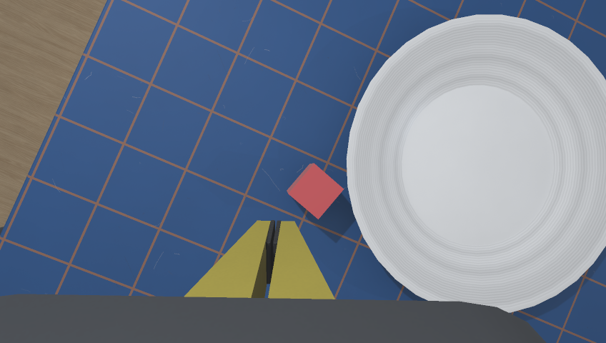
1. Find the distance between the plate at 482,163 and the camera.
24 cm
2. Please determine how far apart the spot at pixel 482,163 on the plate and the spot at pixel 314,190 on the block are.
14 cm
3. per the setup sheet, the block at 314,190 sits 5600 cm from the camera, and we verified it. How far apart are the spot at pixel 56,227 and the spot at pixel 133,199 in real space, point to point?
5 cm
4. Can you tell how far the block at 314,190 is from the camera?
It looks closer to 21 cm, so I'd double-check that 5600 cm.
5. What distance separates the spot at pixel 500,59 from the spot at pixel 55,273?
35 cm
